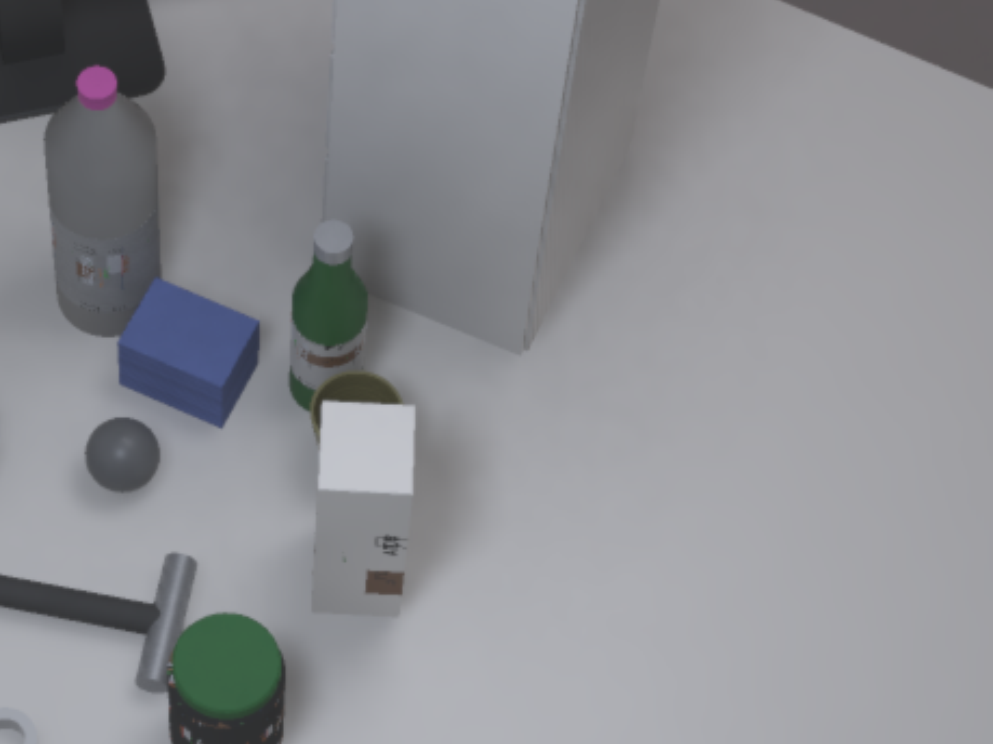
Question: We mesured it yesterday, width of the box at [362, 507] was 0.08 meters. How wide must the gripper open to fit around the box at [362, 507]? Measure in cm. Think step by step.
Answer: True span ~ 8.0 cm, as given
There's nothing to calculate: the width is 8.0 cm.
